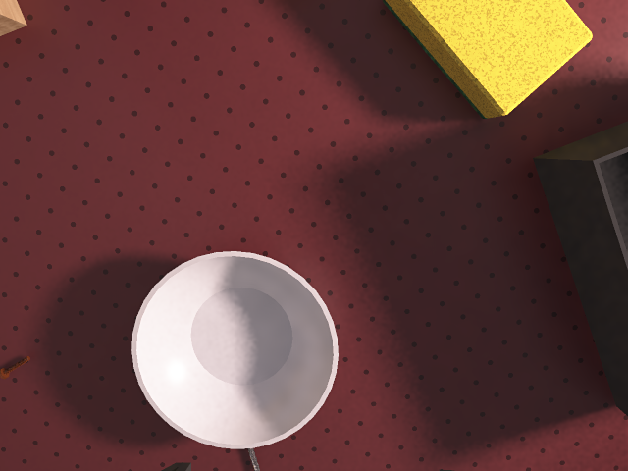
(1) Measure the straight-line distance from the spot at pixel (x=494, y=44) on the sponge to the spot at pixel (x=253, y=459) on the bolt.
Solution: Roughly 11.9in
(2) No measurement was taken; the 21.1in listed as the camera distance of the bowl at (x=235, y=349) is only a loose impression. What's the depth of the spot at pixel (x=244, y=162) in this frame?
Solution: Roughly 13.8in
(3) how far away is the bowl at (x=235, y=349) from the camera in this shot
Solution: Roughly 14.4in
